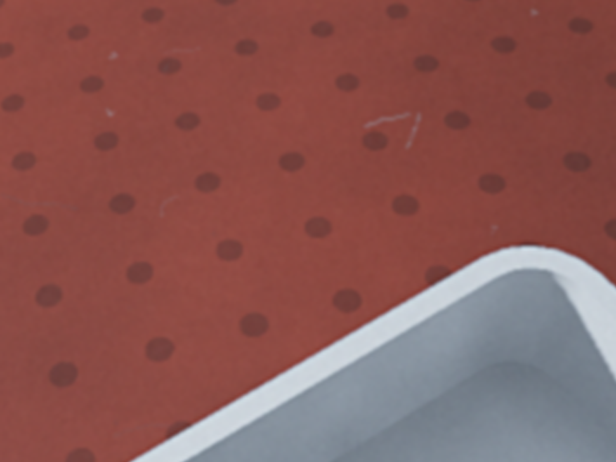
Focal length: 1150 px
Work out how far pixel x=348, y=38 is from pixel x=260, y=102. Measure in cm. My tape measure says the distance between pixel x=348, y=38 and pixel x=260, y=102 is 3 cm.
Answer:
I get 3 centimetres.
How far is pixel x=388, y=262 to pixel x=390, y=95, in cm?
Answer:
It comes to 4.9 centimetres.
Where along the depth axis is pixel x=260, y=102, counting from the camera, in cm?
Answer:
Depth: 27.5 centimetres.
